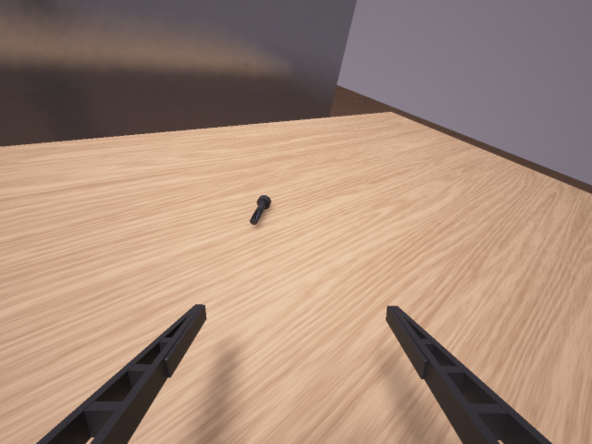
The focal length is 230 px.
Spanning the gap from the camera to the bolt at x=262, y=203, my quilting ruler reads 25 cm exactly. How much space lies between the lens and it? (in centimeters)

25 centimetres

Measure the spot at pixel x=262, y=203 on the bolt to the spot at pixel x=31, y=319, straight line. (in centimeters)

18.5 centimetres

